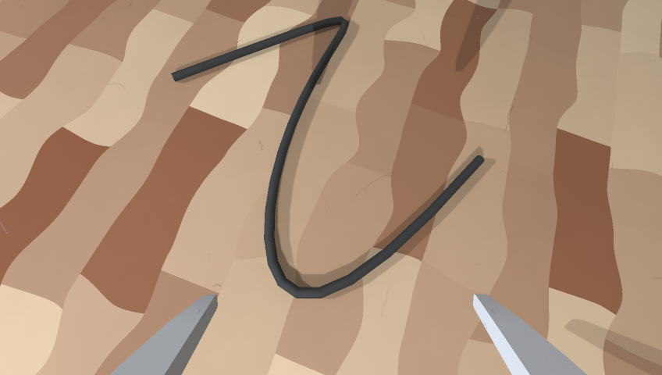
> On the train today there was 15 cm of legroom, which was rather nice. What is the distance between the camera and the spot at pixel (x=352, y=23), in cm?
About 30.6 centimetres.
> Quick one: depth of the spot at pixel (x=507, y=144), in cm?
Looks like 26.7 centimetres.
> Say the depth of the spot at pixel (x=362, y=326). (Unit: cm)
Close to 21.1 centimetres.
